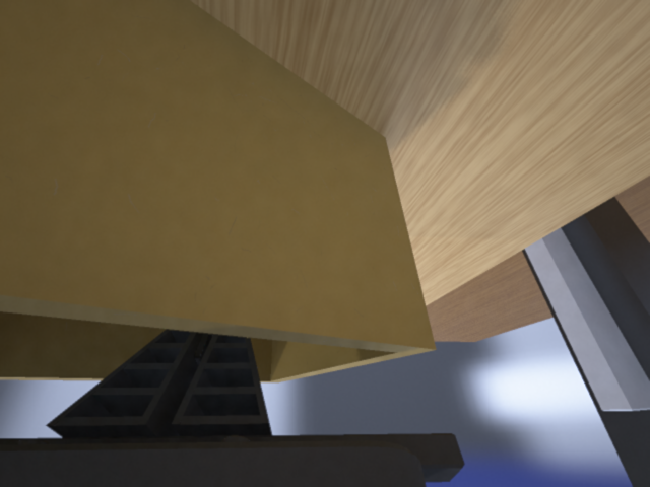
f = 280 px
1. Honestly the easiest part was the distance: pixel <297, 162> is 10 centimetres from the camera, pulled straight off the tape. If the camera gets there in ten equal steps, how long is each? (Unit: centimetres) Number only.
1
